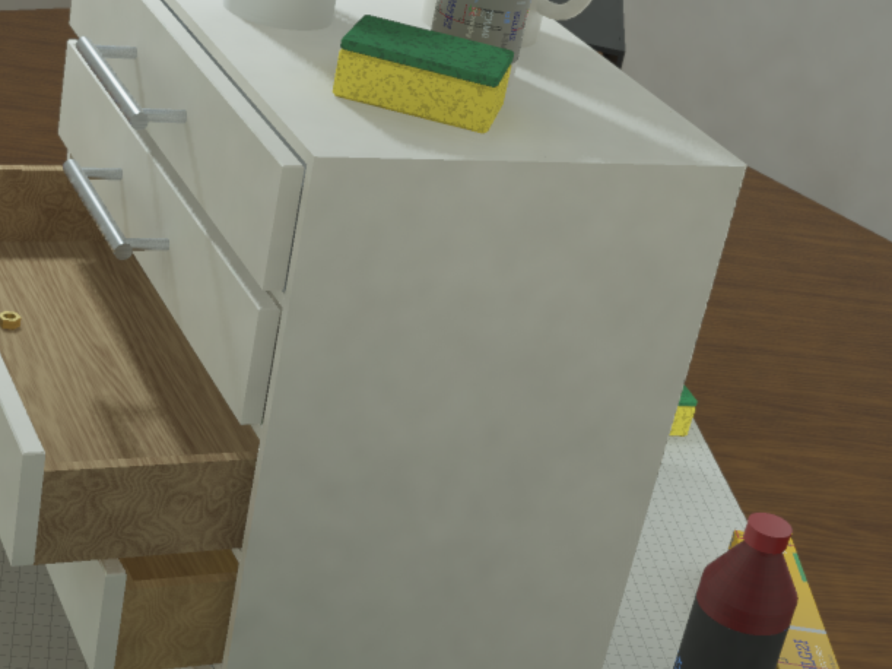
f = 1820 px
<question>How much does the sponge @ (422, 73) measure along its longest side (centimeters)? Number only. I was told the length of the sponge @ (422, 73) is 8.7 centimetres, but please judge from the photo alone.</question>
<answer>9.3</answer>
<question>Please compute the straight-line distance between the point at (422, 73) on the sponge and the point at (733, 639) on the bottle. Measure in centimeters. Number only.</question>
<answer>45</answer>
